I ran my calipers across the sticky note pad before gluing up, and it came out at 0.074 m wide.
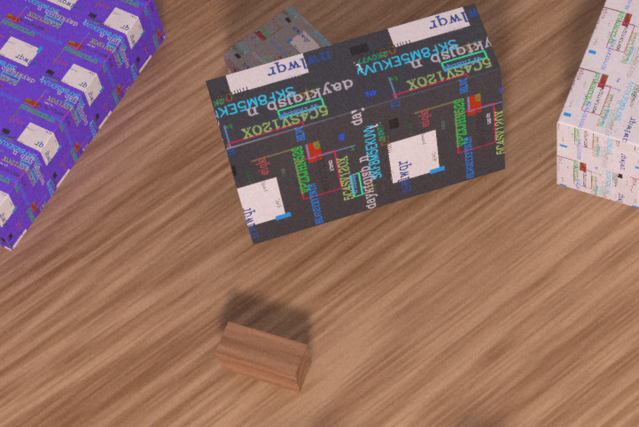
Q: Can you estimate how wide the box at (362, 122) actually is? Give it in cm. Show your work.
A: Distance ≈ 129.9 cm
Edge pixels: (230, 162), (500, 84)
Apparent span = √((500 - 230)² + (162 - 84)²) = 281 px
Focal length ≈ 1820 px
Real span = distance × apparent span / focal length = 129.9 × 281 / 1820 = 20.1 cm
